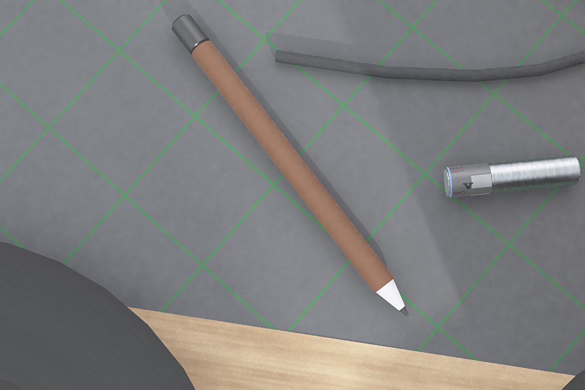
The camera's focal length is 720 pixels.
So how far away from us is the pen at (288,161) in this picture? 9.7 inches.
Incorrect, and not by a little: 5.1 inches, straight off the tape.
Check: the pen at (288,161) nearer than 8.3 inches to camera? Yes.
